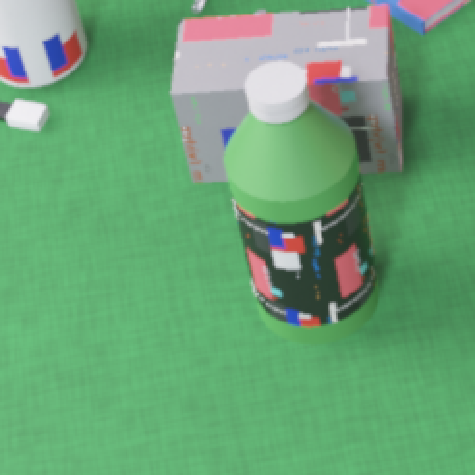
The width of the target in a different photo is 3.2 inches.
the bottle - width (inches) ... 2.5
